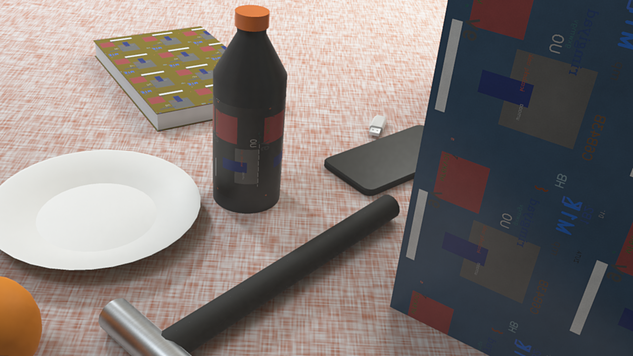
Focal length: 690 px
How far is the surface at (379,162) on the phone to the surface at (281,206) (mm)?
Estimated: 134 mm.
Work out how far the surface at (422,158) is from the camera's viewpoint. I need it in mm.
It's roughly 493 mm from the lens.
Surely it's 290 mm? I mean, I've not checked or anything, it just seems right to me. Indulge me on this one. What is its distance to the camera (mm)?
I'd estimate 493 mm.
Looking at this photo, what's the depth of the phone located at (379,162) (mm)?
Roughly 753 mm.
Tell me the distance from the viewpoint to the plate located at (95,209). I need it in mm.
About 646 mm from the camera.
